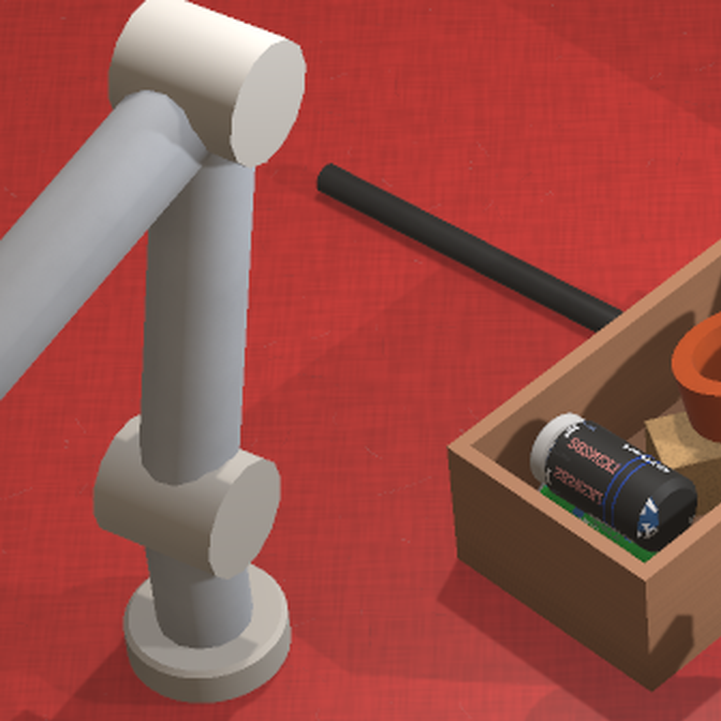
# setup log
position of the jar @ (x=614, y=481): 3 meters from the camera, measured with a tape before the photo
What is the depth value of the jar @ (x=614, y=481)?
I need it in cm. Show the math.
Depth = 300.0 cm (from the question)
There's nothing to calculate: the depth is 300.0 cm.
